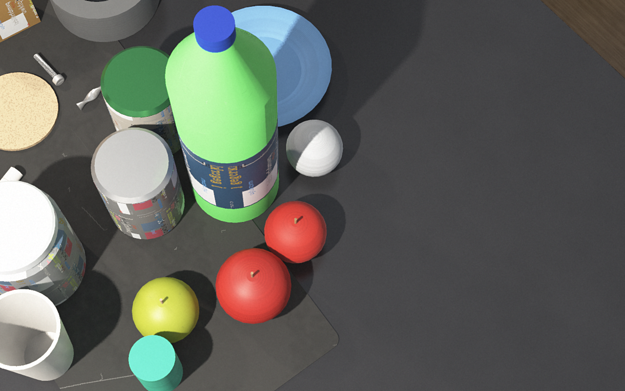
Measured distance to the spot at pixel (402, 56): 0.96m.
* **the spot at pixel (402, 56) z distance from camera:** 0.96m.
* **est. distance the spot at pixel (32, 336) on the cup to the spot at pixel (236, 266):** 0.187m.
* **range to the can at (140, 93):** 0.829m.
